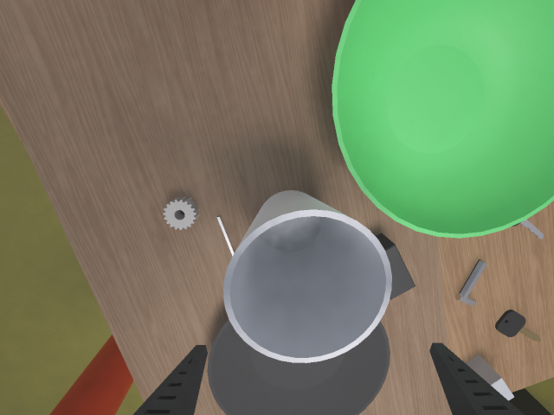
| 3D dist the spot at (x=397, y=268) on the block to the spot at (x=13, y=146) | 109.2 cm |
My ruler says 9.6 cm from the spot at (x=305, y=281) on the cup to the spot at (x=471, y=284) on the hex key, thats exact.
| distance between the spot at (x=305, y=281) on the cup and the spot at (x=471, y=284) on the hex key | 9.6 cm |
